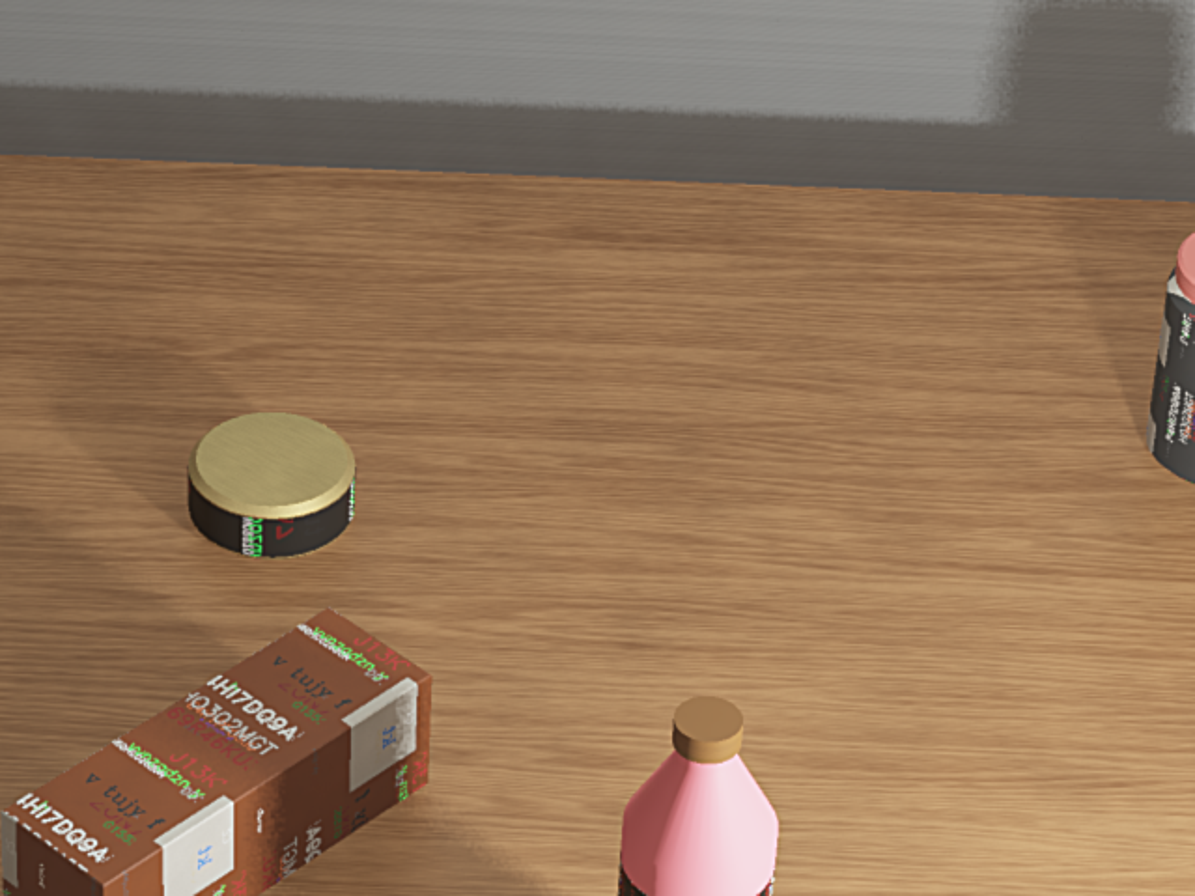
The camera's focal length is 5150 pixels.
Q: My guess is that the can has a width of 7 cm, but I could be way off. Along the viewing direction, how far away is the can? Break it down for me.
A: Physical size ≈ 8.3 cm
Edges: (189, 486), (353, 486)
Apparent size = 353 − 189 = 164 px
Distance from the camera = focal length × physical size ÷ apparent size = 5150 × 8.3 ÷ 164 = 260.6 cm
